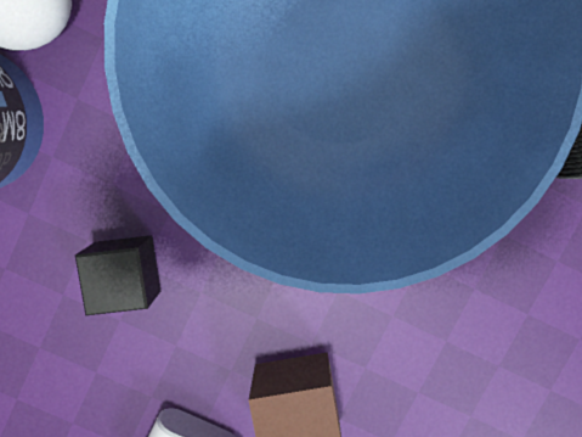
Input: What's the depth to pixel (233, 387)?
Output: I'd estimate 25.5 cm.
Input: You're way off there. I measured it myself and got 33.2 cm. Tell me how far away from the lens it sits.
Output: According to the information above, 33.2 cm.
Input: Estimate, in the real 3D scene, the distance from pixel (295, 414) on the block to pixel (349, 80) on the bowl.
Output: It comes to 16.3 cm.
